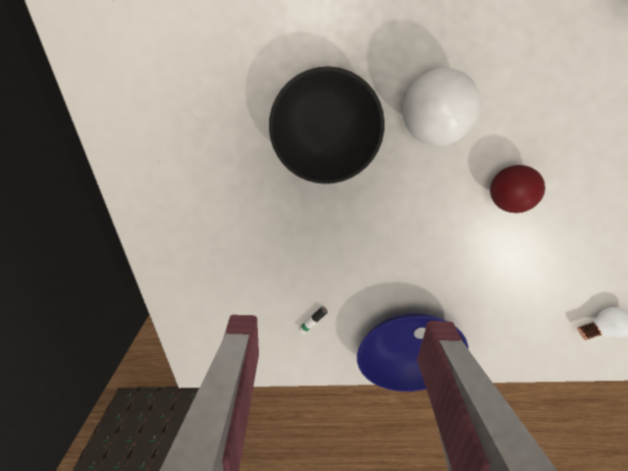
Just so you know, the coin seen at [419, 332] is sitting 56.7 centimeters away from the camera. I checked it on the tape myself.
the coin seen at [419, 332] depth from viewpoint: 56.7 centimeters
